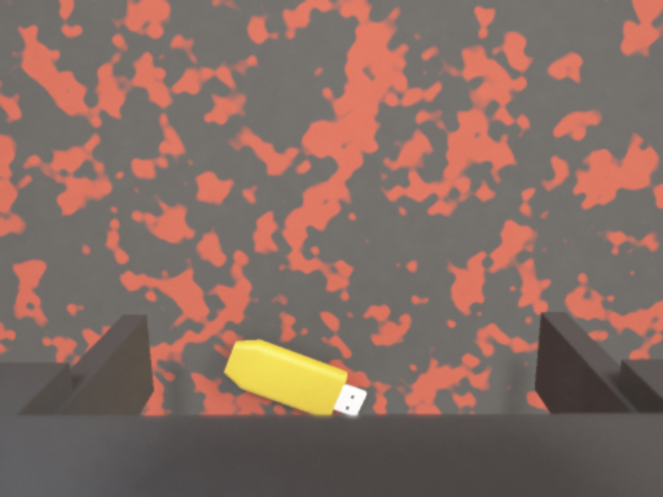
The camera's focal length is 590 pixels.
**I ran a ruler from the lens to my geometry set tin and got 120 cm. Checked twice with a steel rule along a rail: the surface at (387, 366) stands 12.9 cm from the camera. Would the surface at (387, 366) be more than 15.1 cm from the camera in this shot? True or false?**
false

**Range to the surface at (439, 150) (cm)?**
roughly 11.7 cm

